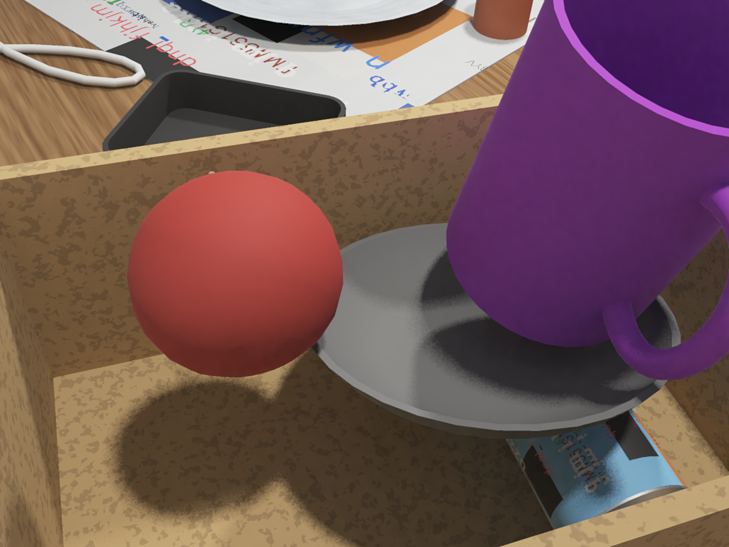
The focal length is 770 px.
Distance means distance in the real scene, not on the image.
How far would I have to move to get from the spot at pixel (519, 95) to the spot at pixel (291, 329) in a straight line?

9.9 cm

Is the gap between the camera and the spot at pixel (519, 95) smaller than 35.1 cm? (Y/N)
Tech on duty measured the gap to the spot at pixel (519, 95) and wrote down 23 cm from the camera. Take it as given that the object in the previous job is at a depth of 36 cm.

Y

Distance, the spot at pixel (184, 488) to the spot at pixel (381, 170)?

16 cm

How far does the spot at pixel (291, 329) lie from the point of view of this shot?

23.3 cm

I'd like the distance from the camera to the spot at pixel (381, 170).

33.7 cm

